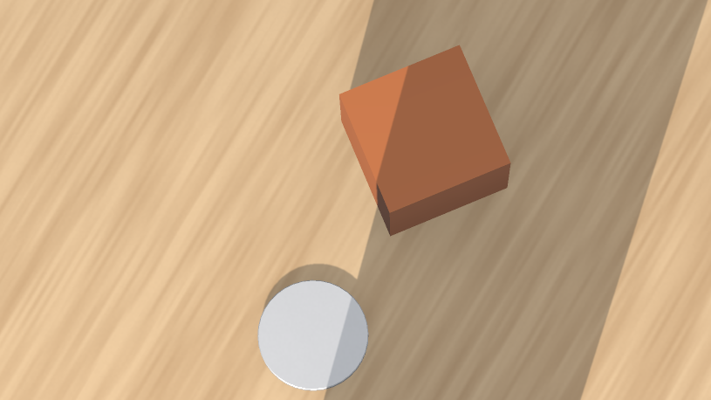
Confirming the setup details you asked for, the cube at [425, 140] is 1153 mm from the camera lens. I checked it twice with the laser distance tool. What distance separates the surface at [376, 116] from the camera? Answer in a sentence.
It's 1155 mm away.
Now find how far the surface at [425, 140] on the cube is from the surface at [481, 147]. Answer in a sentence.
I get 18 mm.
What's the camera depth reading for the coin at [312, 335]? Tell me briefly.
1180 mm from the camera.
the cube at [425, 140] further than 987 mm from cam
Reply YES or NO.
YES.
